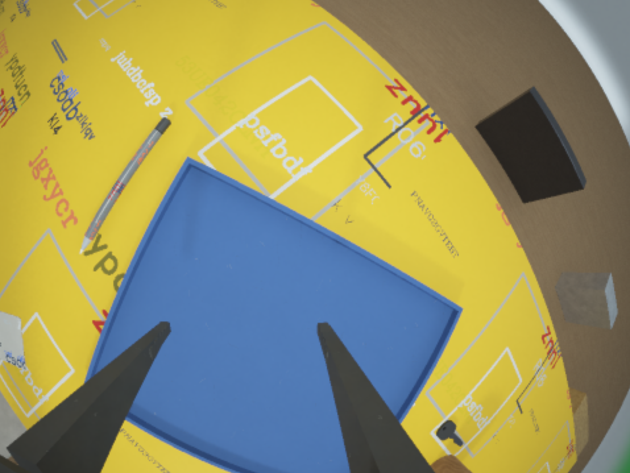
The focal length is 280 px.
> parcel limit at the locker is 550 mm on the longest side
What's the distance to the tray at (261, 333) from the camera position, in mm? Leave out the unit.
188
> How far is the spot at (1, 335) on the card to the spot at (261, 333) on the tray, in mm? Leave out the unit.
269
